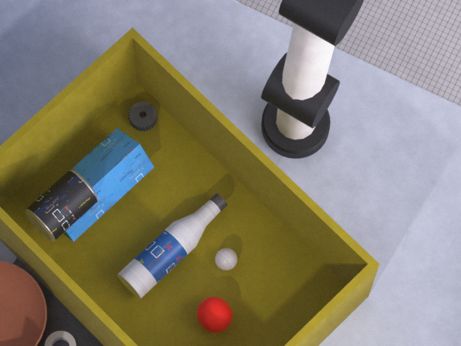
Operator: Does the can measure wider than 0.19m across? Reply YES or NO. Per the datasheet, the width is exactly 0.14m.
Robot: NO
